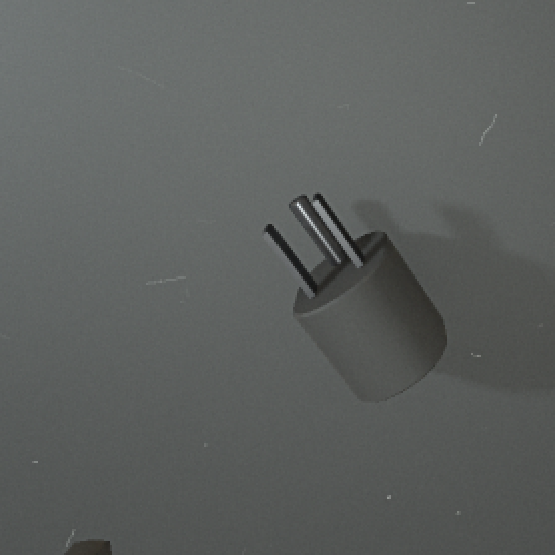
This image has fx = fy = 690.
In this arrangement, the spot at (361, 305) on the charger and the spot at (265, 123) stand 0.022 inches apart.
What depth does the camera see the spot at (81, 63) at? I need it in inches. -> 6.6 inches.
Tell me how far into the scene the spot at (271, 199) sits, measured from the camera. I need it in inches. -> 6.8 inches.
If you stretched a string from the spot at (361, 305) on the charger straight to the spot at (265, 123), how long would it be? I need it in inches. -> About 2.1 inches, going by the photo. Is 0.022 inches a typo?
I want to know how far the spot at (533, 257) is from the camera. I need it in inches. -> 6.6 inches.
